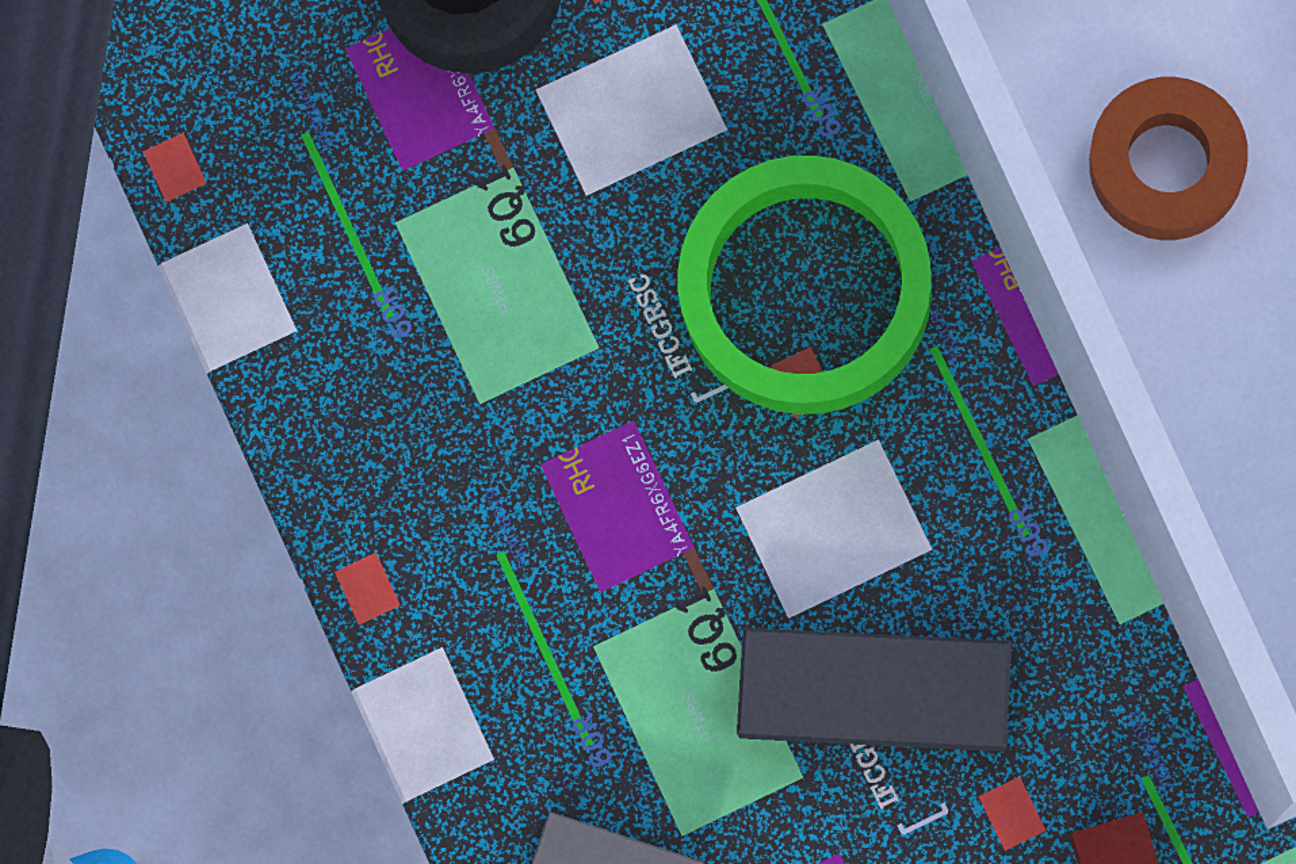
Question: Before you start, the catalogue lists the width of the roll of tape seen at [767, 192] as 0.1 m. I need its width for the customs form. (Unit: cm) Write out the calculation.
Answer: Real size ≈ 10.0 cm (given)
Answer: 10.0 cm
